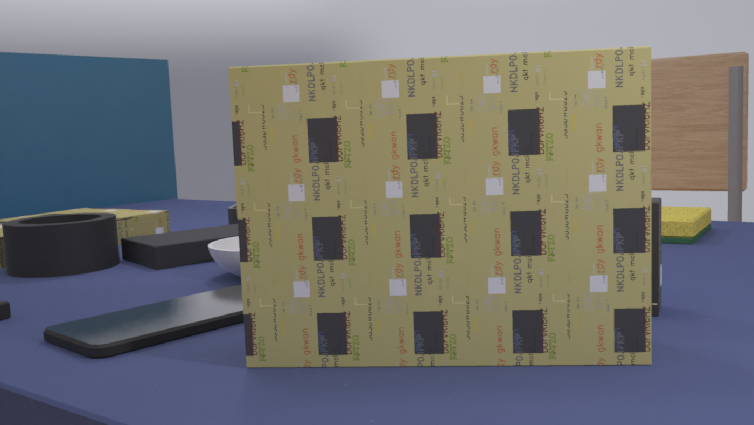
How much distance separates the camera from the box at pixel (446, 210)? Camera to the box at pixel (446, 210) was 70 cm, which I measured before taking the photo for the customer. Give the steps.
Depth ≈ 70.0 cm (given)
Answer: 70.0 cm
